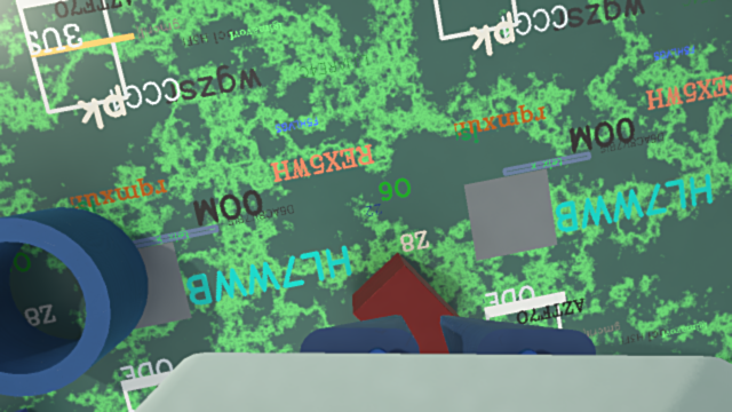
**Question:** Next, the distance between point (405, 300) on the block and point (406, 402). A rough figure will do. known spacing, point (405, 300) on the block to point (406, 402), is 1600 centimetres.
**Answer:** That 1600 centimetres doesn't fit this picture. I'd estimate 19 centimetres.

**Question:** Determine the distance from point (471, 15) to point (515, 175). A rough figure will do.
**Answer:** 11 centimetres

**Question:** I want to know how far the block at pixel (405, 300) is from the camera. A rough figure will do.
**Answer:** 27 centimetres

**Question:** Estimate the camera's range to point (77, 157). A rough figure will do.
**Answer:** 28 centimetres

